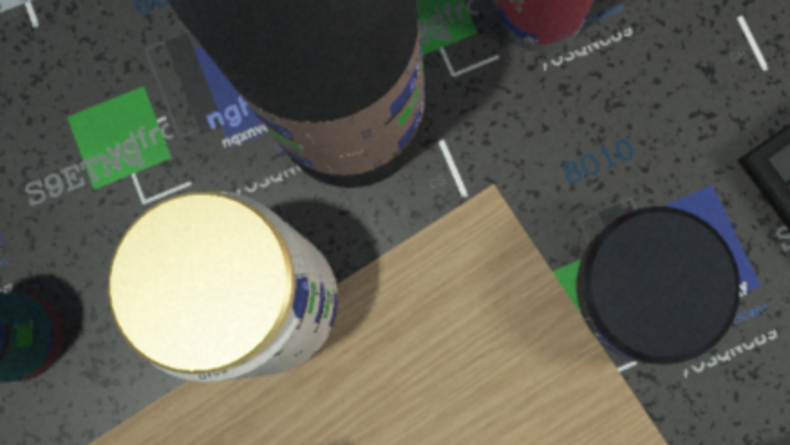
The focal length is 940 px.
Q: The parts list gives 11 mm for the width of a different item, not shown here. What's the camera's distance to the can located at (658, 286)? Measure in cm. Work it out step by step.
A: Actual size ≈ 8.6 cm
Endpoints: (577, 285), (740, 285)
Size in pixels = 740 - 577 = 163 px
Depth = focal length × actual size / size in pixels = 940 × 8.6 / 163 = 49.6 cm
